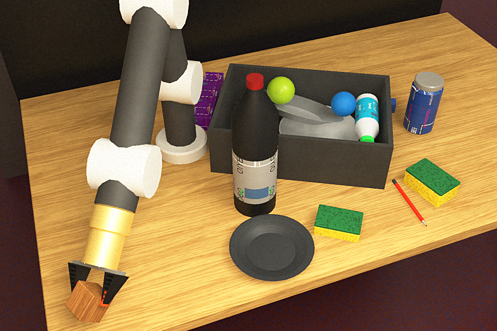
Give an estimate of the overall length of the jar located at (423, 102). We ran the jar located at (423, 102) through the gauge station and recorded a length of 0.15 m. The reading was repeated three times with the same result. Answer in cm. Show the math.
True size ~ 15.0 cm (from the question)
There's nothing to calculate: the length is 15.0 cm.
